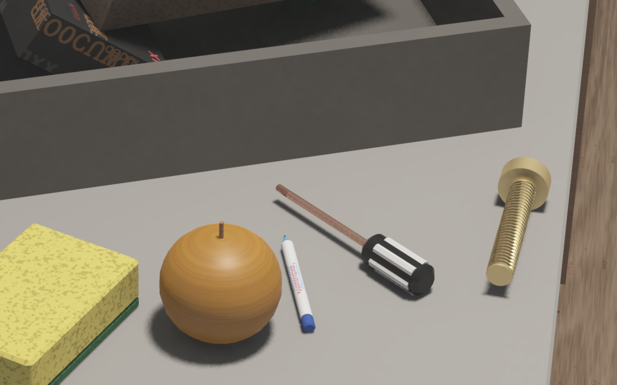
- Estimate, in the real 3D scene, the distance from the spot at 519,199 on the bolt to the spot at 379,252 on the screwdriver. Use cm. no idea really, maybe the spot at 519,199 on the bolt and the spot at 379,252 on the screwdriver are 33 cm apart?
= 10
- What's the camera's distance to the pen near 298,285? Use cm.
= 141
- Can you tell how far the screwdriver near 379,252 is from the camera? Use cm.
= 142
